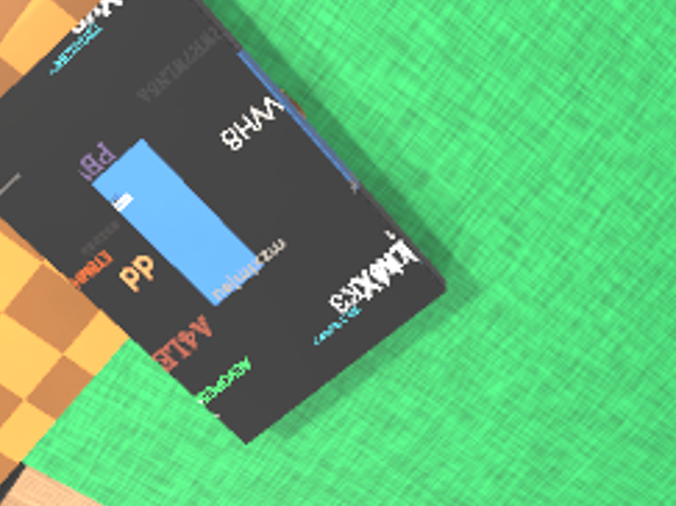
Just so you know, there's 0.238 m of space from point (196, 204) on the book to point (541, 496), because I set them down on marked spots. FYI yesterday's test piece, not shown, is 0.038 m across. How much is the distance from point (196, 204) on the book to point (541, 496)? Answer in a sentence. The answer is 0.238 m.
